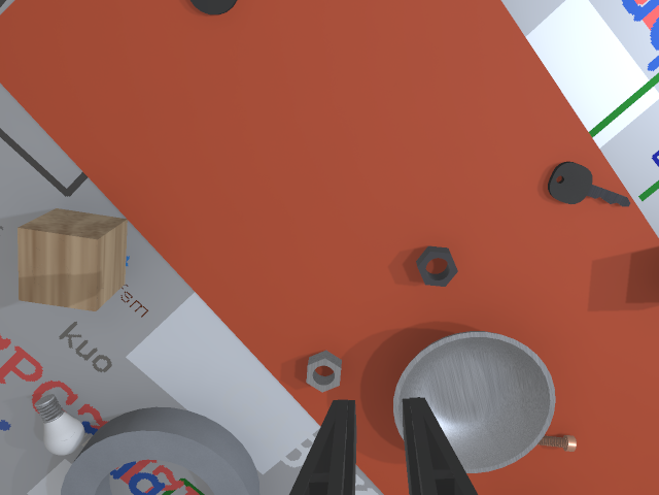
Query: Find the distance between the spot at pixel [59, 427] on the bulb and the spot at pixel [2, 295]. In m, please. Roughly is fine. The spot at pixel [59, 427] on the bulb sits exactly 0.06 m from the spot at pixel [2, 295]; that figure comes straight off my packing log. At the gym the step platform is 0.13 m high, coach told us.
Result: 0.06
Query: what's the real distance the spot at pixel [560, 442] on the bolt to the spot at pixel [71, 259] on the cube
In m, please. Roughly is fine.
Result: 0.21
